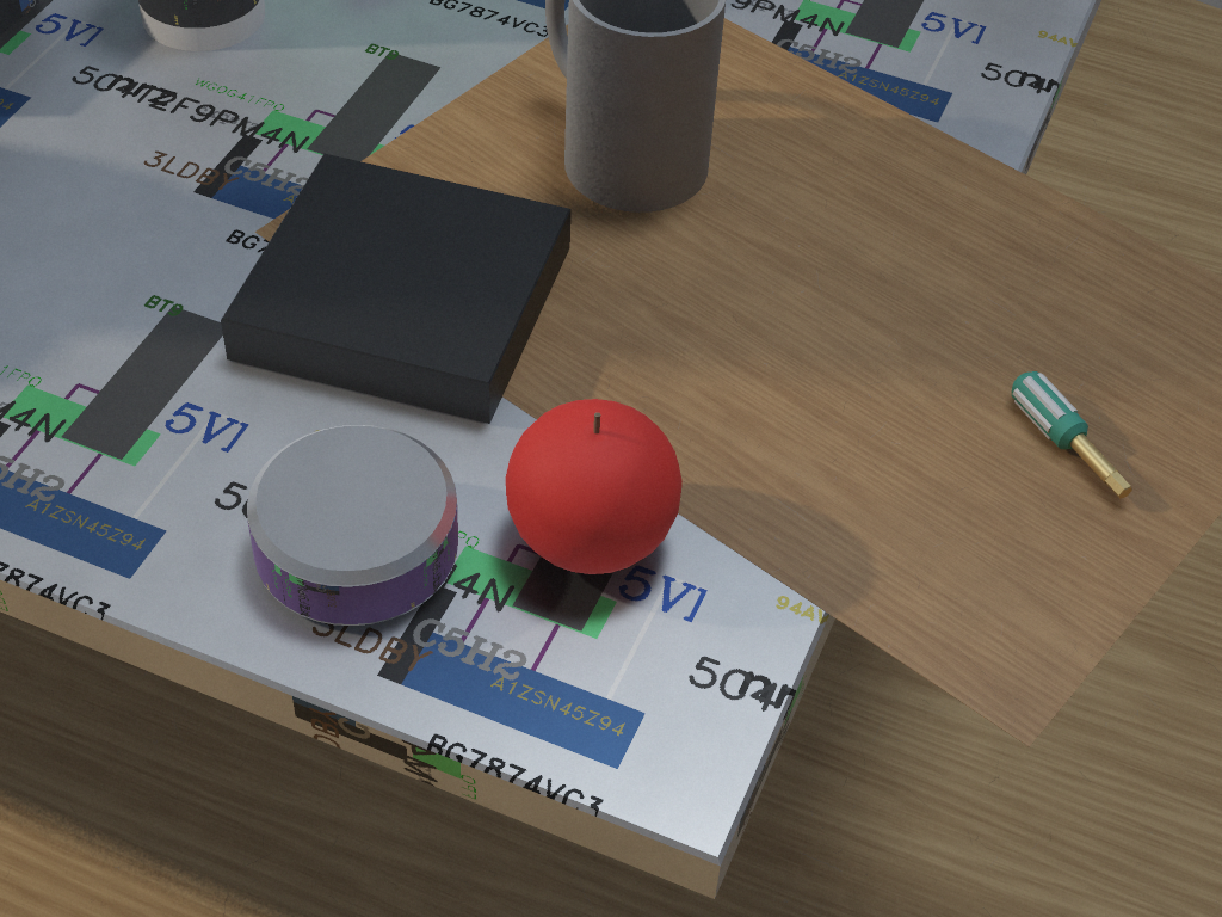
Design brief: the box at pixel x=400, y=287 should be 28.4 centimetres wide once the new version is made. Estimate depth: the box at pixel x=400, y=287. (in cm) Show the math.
Actual span ~ 13.0 cm
Opposite edges: (263, 251), (537, 318)
Span in pixels = sqrt((537 - 263)**2 + (318 - 251)**2) = 282 px
Focal length ~ 1840 px
Depth = focal length * actual span / span in pixels = 1840 * 13.0 / 282 = 84.8 cm
